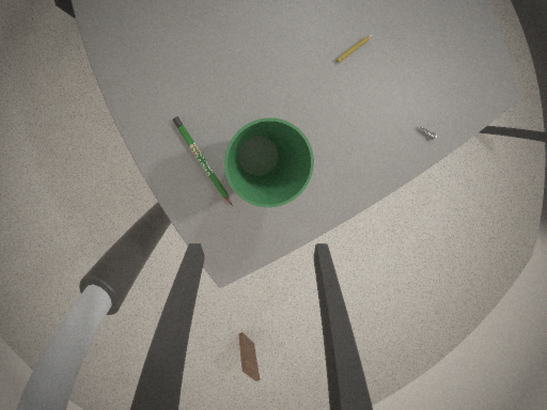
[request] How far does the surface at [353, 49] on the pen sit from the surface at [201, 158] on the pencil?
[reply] 0.279 m
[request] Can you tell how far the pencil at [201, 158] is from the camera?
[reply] 0.289 m
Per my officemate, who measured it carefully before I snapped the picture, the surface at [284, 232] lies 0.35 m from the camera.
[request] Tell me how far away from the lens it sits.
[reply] 0.35 m
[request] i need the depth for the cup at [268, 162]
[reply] 0.312 m
